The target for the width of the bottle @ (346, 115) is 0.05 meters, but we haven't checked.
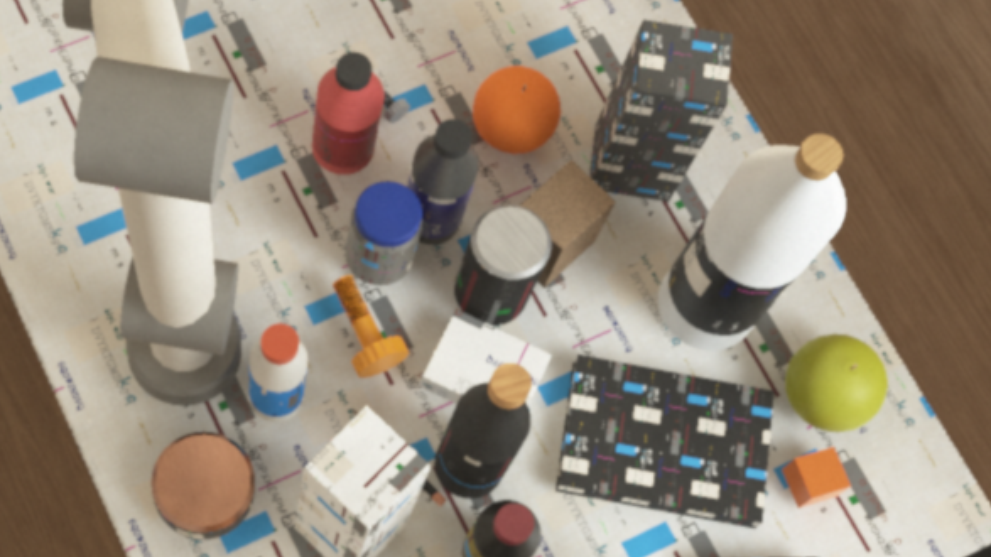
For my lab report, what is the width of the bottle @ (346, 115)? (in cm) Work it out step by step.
Distance from the camera ≈ 140.9 cm
Endpoints: (316, 109), (378, 117)
Size in pixels = sqrt((378 - 316)^2 + (117 - 109)^2) = 63 px
Focal length ≈ 1670 px
Real size = distance from the camera * size in pixels / focal length = 140.9 * 63 / 1670 = 5.3 cm
